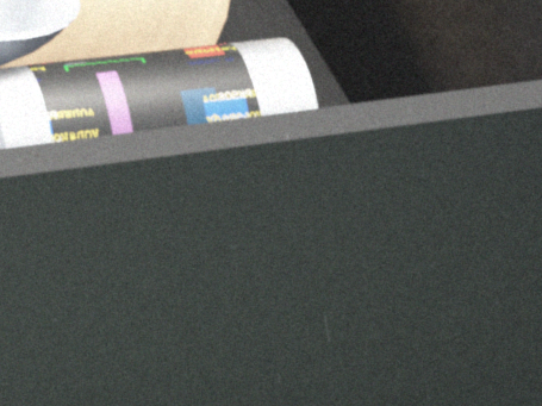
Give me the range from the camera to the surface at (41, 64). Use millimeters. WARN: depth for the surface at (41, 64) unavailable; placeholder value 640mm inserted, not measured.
653mm.
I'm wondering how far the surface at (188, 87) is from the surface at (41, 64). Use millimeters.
39mm.
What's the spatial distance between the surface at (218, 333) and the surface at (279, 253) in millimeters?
24mm.
